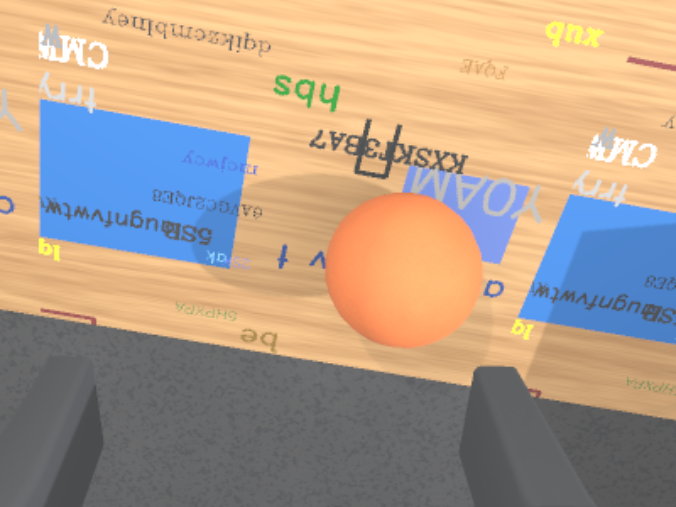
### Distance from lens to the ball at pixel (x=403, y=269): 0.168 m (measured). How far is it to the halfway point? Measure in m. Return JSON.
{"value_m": 0.084}

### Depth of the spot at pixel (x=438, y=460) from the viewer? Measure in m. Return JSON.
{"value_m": 0.265}

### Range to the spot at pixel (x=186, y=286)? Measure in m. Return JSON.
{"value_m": 0.218}

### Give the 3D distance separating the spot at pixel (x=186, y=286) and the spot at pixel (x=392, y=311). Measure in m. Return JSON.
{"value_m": 0.081}

